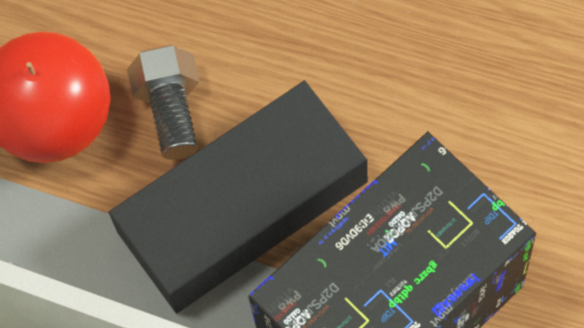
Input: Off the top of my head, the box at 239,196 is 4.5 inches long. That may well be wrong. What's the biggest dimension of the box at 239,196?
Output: 4.8 inches
